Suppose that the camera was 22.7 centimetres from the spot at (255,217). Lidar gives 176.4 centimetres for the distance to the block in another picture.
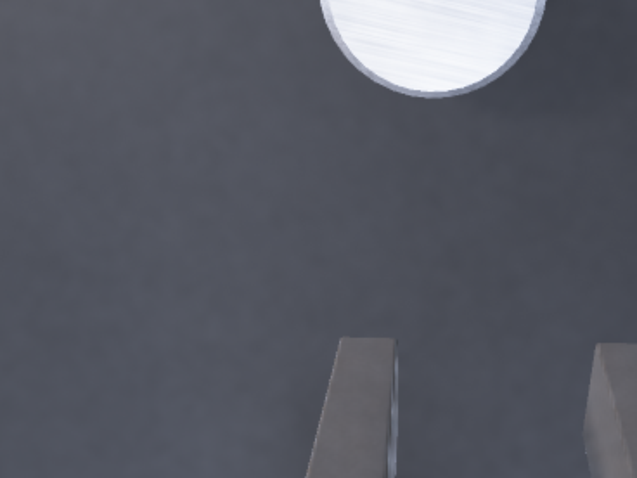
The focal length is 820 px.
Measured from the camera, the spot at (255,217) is 22.7 centimetres away.
